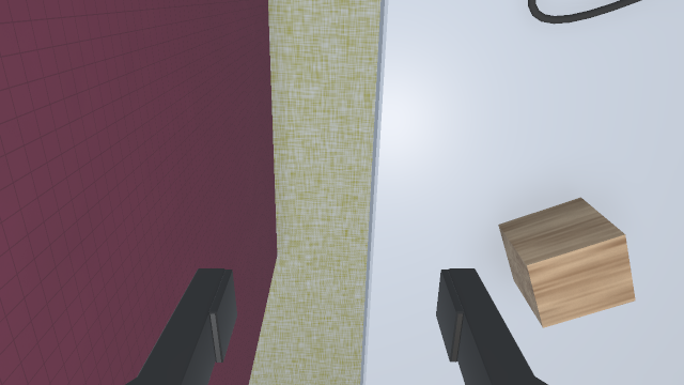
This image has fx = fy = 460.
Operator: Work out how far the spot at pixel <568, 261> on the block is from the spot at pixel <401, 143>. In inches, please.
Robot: 4.9
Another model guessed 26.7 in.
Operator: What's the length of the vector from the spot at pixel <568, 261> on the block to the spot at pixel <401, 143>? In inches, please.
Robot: 4.9
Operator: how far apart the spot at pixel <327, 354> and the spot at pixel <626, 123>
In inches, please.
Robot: 47.8
